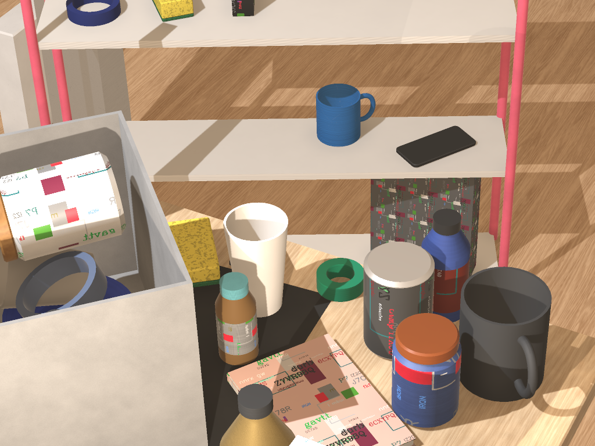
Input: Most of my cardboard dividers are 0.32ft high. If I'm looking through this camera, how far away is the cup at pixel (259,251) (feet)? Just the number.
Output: 5.1
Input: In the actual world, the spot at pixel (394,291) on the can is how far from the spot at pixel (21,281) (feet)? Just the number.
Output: 1.3
